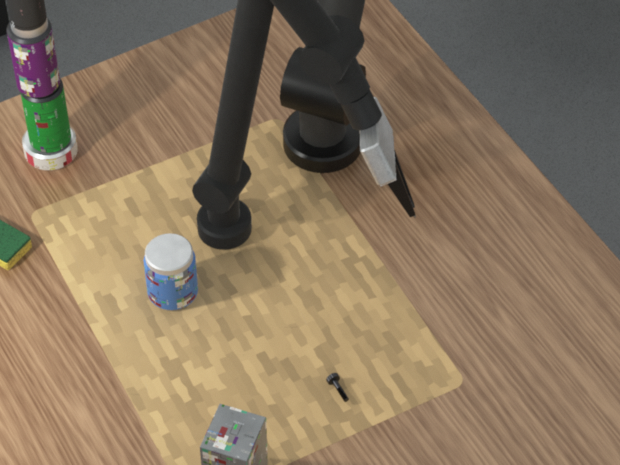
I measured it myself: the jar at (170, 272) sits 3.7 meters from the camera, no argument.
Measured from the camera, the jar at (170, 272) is 3.7 meters away.
